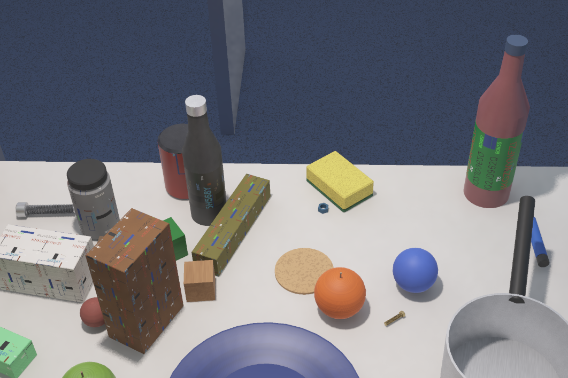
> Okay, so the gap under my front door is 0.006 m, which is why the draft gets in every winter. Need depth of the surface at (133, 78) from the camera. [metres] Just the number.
3.072
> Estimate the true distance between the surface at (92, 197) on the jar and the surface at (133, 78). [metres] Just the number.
1.899
